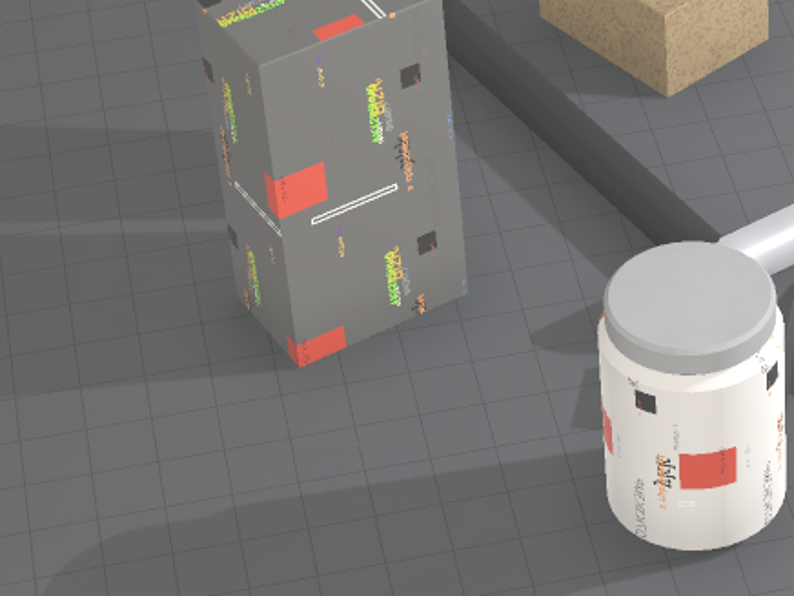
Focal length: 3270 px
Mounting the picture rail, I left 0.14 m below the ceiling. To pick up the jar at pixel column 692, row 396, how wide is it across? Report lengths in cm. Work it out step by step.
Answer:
Distance ≈ 141.5 cm
Edge pixels: (602, 396), (784, 394)
Size in the image = sqrt((784 - 602)^2 + (396 - 394)^2) = 182 px
Actual size = distance * size in the image / focal length = 141.5 * 182 / 3270 = 7.9 cm
